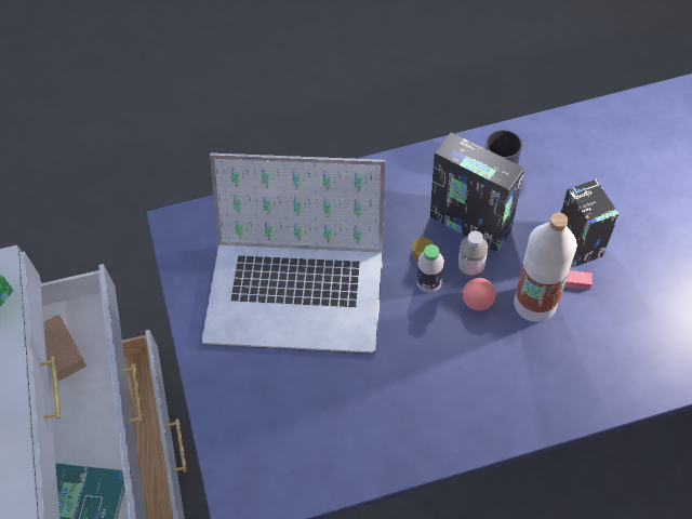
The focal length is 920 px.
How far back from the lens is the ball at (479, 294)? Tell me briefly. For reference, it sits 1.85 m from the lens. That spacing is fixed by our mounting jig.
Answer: The ball at (479, 294) sits 1.85 m from the camera.
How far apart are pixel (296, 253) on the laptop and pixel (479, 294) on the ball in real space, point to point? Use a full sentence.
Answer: A string stretched from pixel (296, 253) on the laptop to pixel (479, 294) on the ball would measure 0.41 m.
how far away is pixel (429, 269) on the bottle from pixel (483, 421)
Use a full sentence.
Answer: From pixel (429, 269) on the bottle to pixel (483, 421) it is 0.32 m.
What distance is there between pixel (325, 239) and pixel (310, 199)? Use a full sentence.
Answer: Measured in 3D, the distance from pixel (325, 239) to pixel (310, 199) is 0.1 m.
